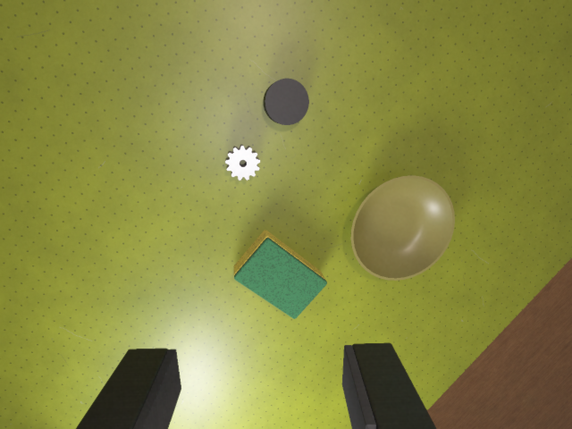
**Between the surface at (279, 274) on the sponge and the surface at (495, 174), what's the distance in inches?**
approx. 12 inches

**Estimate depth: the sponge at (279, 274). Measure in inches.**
approx. 15.3 inches

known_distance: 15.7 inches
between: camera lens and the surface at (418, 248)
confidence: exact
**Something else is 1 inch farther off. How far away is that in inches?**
16.7 inches

